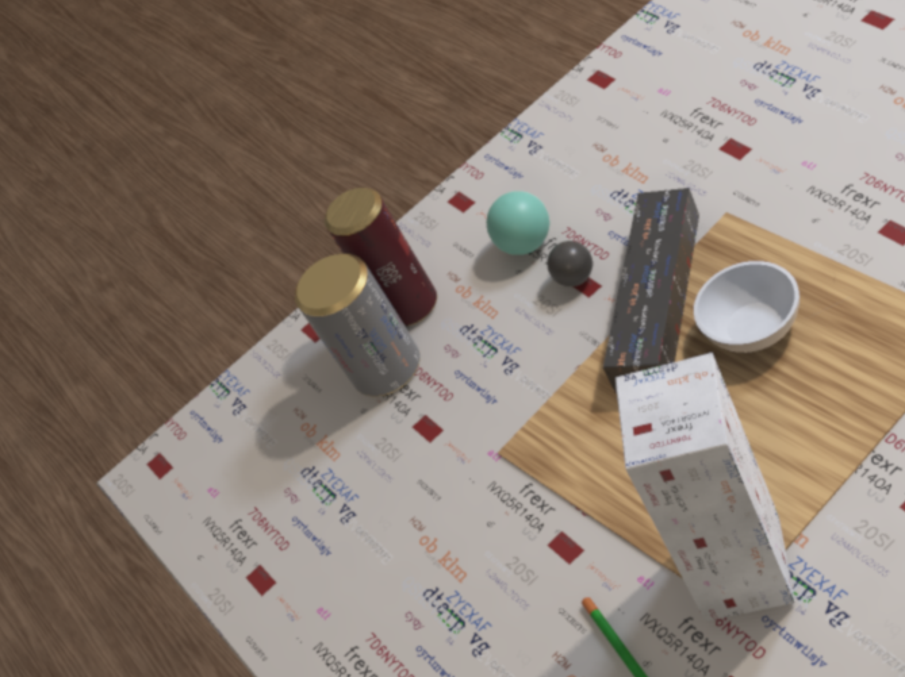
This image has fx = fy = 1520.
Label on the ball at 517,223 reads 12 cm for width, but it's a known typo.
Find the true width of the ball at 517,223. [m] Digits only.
0.05
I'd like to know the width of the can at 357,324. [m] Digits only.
0.06
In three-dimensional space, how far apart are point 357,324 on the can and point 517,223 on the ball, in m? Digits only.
0.18
